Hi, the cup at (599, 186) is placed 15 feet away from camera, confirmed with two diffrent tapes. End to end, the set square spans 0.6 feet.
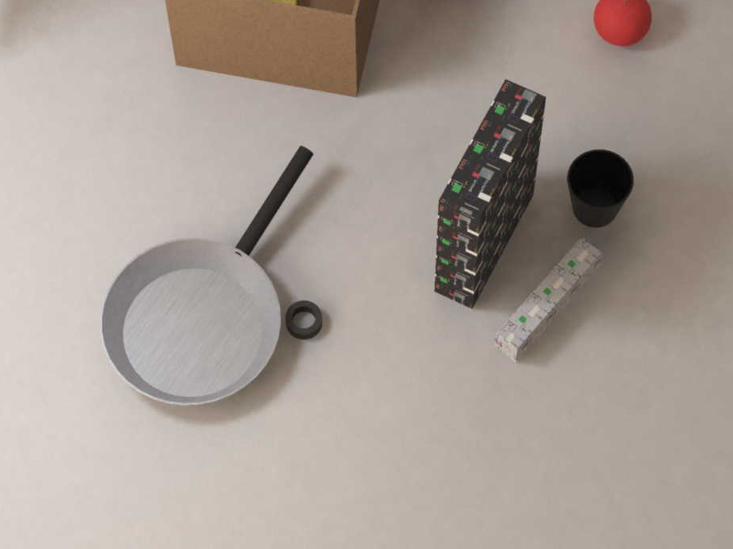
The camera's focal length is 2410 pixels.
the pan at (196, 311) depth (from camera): 14.7 feet.
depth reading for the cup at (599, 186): 15 feet.
